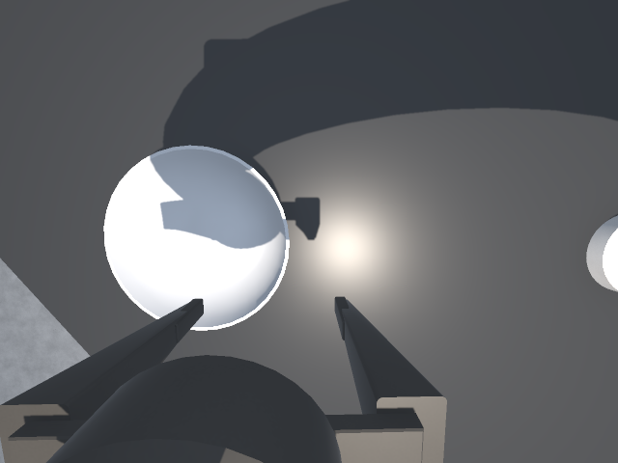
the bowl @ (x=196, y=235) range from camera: 30.2 centimetres
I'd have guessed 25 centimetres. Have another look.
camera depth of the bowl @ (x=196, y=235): 30.2 centimetres
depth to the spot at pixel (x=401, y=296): 30.8 centimetres
